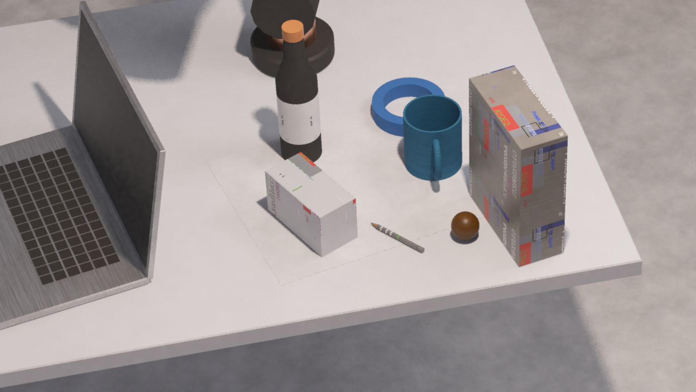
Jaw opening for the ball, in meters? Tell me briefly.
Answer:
Roughly 0.04 m.
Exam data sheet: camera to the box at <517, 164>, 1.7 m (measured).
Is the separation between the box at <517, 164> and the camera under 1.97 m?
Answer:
Yes.
